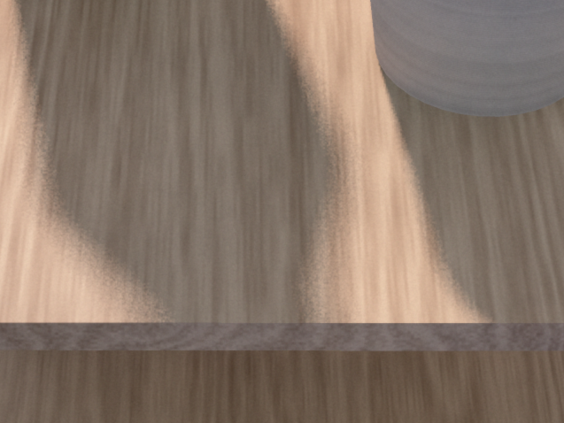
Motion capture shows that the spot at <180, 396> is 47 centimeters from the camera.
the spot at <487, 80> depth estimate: 36.2 centimeters
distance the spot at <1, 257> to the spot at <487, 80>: 10.1 centimeters
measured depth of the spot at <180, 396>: 47 centimeters
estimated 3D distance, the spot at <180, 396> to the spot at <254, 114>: 12.2 centimeters
